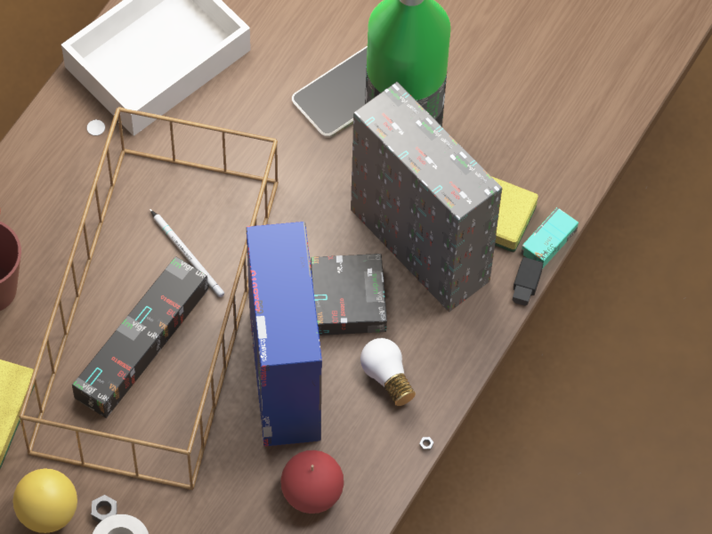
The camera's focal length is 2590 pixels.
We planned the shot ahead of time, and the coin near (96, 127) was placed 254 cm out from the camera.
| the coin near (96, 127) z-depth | 254 cm |
